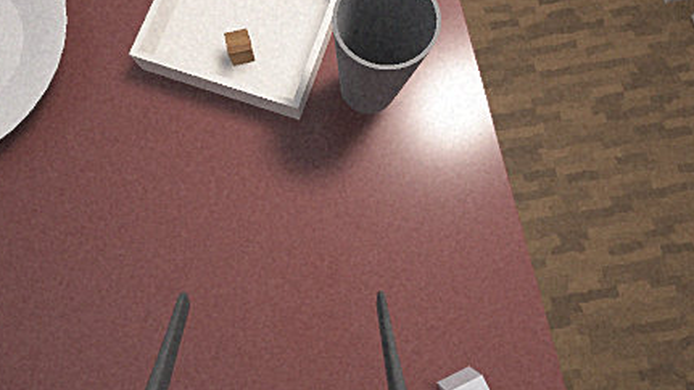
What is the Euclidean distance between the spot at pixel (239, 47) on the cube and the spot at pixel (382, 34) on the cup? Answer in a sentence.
The distance from the spot at pixel (239, 47) on the cube to the spot at pixel (382, 34) on the cup is 12.8 cm.

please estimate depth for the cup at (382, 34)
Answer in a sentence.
The range from the camera to the cup at (382, 34) is 34 cm.

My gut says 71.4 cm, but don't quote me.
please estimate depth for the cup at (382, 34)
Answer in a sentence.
Relative to the camera, the cup at (382, 34) sits at a depth of 34 cm.

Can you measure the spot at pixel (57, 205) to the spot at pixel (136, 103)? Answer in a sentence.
A string stretched from the spot at pixel (57, 205) to the spot at pixel (136, 103) would measure 11.8 cm.

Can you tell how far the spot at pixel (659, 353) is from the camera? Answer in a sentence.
The range from the camera to the spot at pixel (659, 353) is 127.4 cm.

